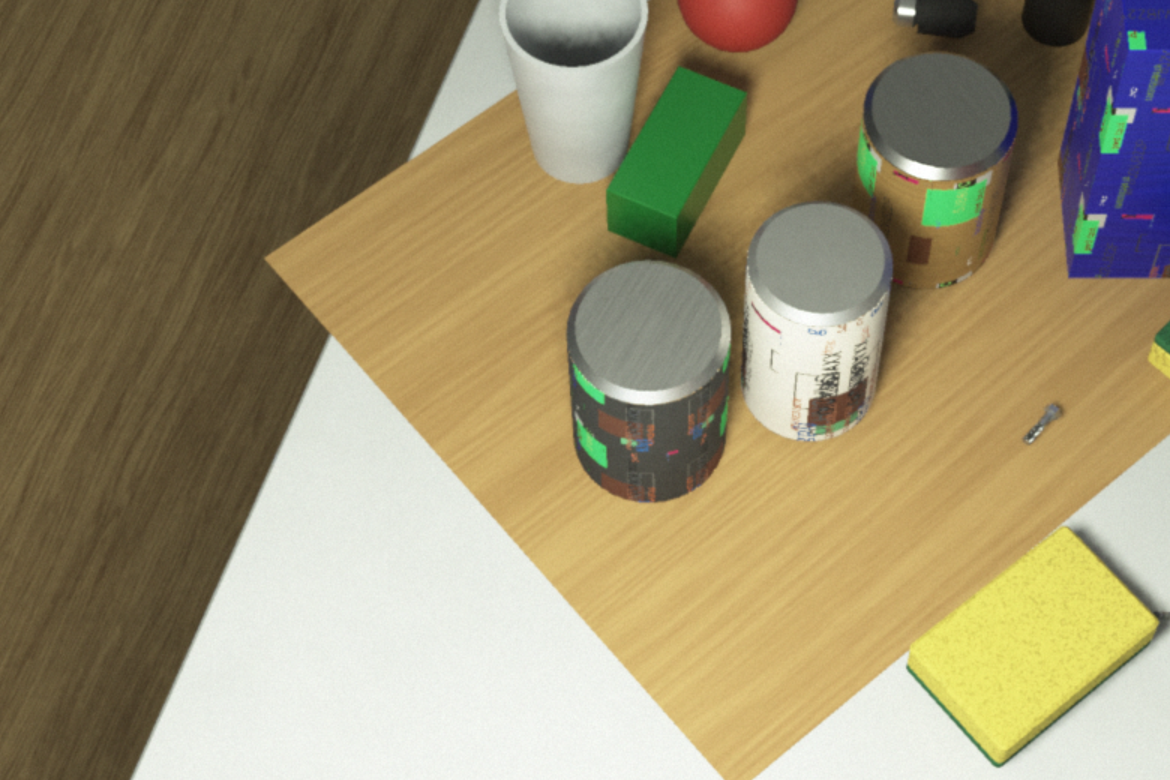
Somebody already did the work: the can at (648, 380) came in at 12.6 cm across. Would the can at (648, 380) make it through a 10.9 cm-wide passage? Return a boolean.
False
